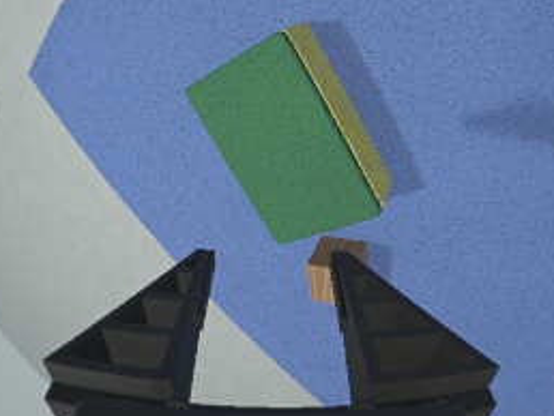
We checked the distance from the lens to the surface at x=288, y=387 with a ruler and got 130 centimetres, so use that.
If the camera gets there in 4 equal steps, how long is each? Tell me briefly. That comes to 32.5 centimetres.
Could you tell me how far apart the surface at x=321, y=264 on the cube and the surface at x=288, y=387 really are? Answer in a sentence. From the surface at x=321, y=264 on the cube to the surface at x=288, y=387 it is 123.8 centimetres.
